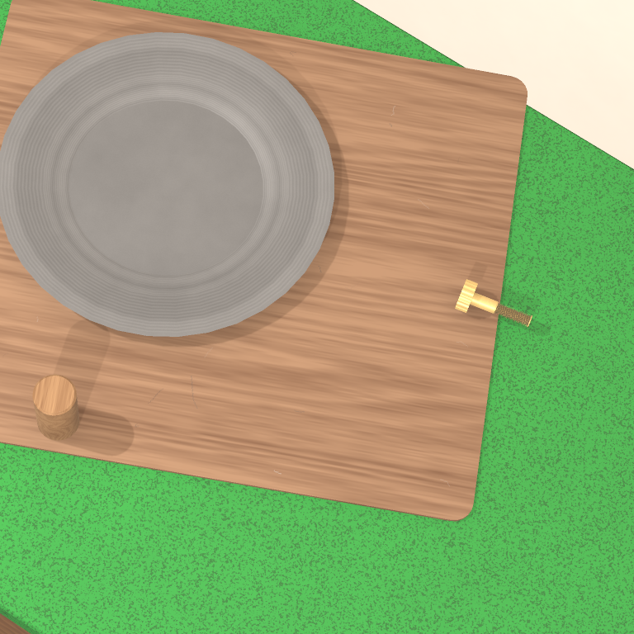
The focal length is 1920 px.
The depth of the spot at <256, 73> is 4.9 ft.
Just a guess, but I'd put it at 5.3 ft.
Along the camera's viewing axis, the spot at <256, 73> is 4.9 ft out.
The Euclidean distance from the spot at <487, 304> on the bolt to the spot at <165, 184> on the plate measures 0.9 ft.
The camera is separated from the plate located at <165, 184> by 4.8 ft.
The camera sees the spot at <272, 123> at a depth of 4.9 ft.
